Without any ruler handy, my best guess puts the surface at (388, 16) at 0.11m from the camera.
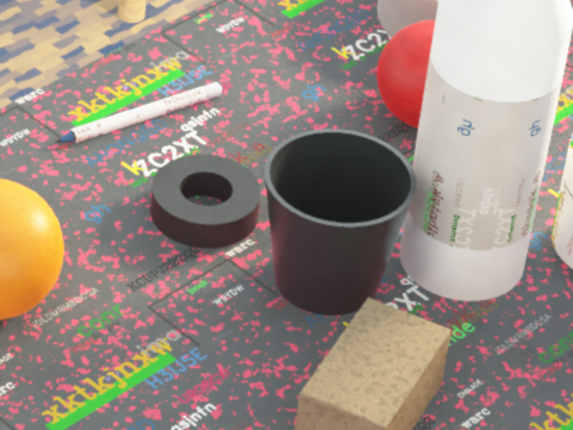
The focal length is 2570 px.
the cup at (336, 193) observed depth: 1.53m
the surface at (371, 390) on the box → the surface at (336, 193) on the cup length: 0.17m
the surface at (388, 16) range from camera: 1.71m
